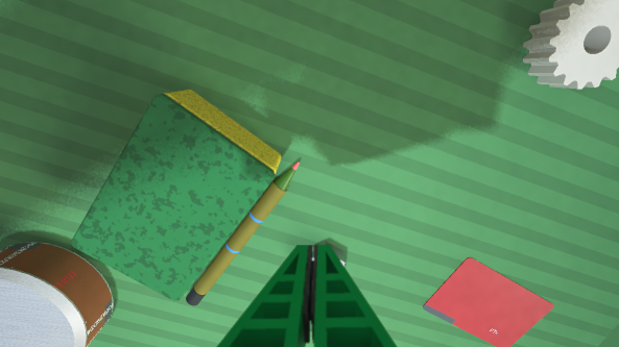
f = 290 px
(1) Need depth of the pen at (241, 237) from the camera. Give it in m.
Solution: 0.188 m
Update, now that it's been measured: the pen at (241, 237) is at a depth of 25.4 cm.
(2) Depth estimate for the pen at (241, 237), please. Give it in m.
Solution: 0.254 m
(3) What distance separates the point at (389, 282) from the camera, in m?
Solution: 0.285 m
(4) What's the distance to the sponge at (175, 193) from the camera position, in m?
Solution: 0.201 m
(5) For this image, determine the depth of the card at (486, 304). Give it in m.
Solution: 0.291 m
